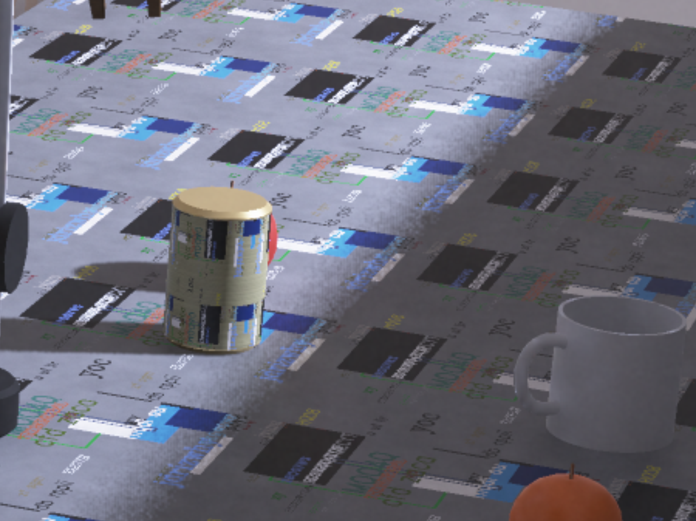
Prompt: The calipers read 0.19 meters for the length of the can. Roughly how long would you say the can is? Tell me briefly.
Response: 0.19 meters end to end.

